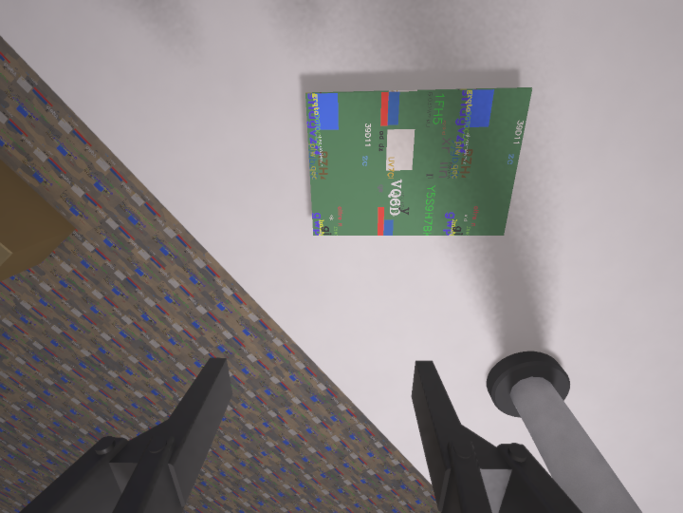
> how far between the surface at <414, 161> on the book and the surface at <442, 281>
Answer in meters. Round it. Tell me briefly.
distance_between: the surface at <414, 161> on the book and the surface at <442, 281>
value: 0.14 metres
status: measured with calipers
Straight line: 0.14 metres.
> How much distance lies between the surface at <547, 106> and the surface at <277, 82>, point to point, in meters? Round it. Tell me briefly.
Straight line: 0.24 metres.
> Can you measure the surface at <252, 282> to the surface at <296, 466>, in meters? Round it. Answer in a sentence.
I get 1.81 metres.
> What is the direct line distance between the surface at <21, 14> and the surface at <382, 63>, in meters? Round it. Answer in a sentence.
It comes to 0.31 metres.
